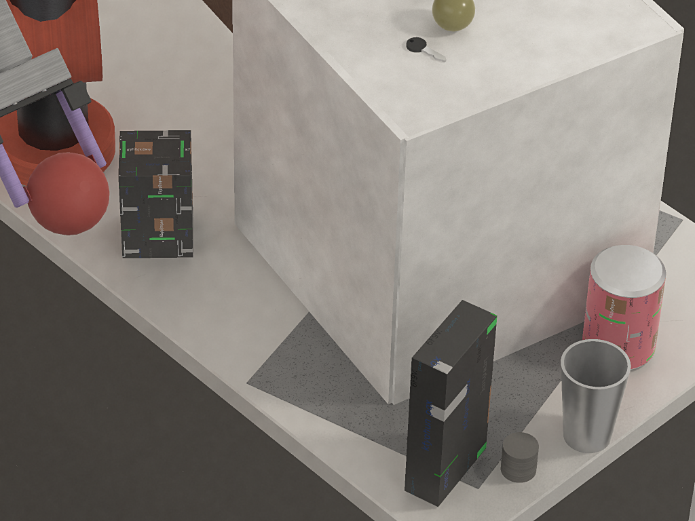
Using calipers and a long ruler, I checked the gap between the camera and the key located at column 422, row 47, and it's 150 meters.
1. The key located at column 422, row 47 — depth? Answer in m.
That 150 meters doesn't fit this picture. I'd estimate 2.51 meters.
